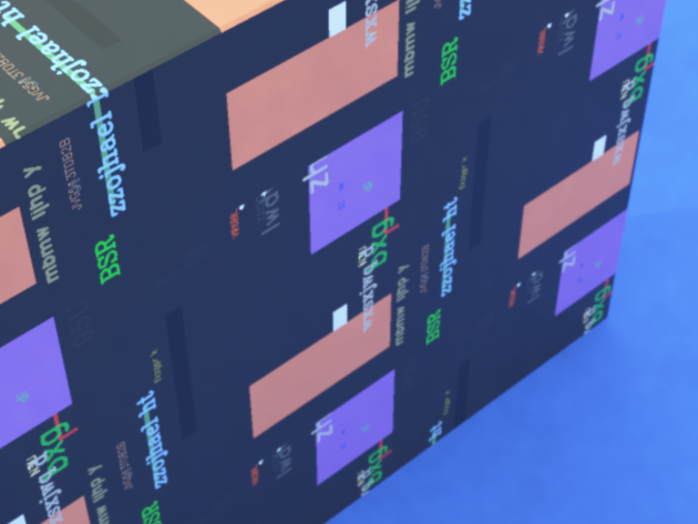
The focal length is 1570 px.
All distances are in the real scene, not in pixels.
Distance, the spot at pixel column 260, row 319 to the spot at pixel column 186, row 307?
approximately 2.9 cm

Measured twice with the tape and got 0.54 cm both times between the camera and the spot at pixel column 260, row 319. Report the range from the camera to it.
I think there's been a mix-up: it looks like 39 cm, not 0.54 cm.

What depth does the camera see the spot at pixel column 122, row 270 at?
approximately 34.2 cm

